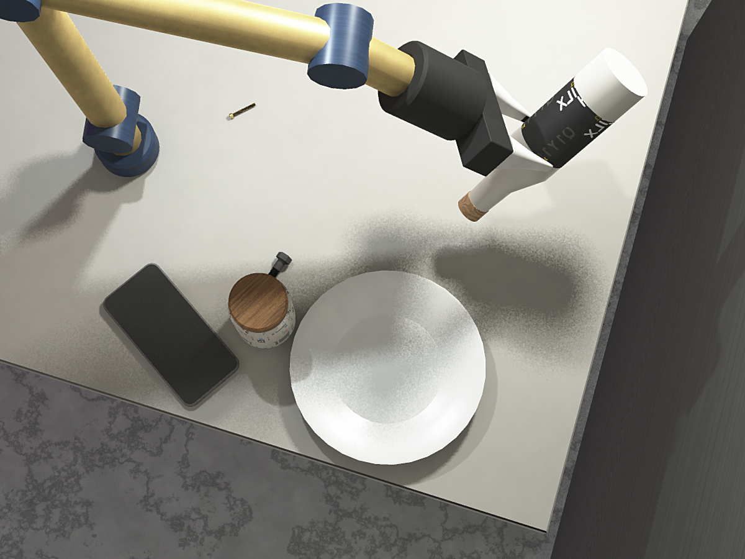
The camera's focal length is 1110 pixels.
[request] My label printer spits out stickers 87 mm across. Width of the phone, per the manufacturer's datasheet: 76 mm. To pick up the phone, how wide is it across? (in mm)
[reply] 76 mm
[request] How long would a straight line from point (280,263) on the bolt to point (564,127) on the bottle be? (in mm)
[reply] Straight line: 355 mm.
